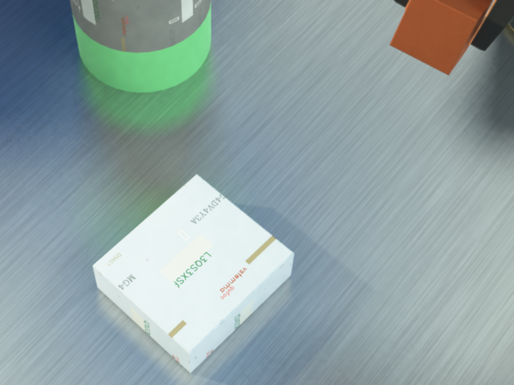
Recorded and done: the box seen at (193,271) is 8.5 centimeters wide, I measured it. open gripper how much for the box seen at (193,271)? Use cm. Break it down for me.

True size = 8.5 cm (given)
No estimate is needed, so the answer is 8.5 cm.
